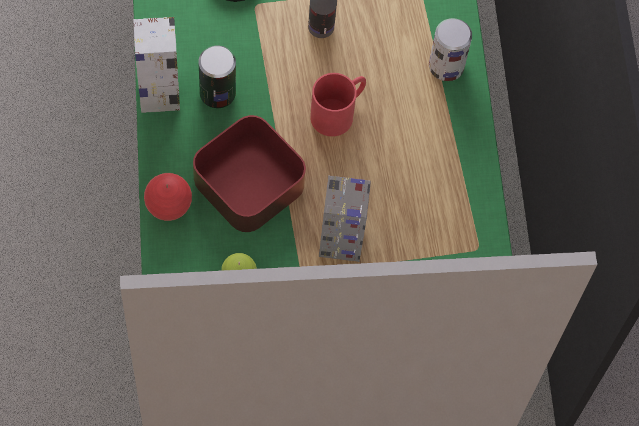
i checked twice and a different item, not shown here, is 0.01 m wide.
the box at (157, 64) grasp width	0.07 m.
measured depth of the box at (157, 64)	2.89 m.
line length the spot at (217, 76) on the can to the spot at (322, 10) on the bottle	0.24 m.
